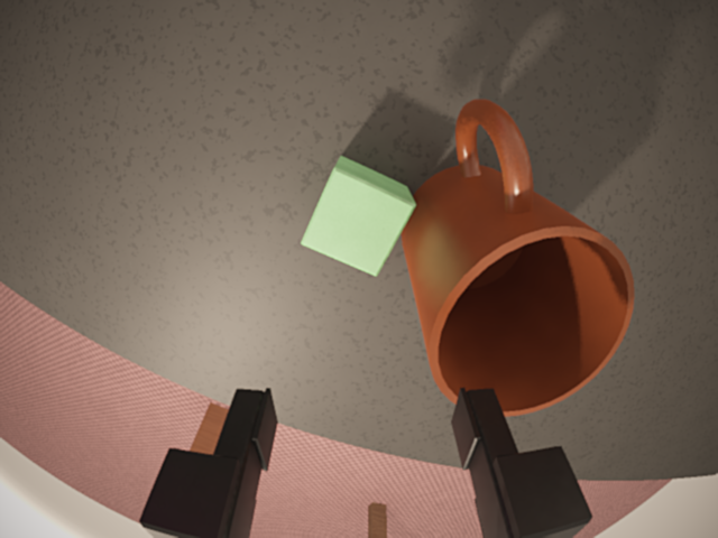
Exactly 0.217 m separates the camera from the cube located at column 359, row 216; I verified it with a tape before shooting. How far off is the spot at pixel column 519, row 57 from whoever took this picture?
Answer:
The depth is 0.213 m.
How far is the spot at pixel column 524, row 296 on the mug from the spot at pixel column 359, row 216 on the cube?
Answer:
I get 0.14 m.
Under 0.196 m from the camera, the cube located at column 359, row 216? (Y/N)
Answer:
N.
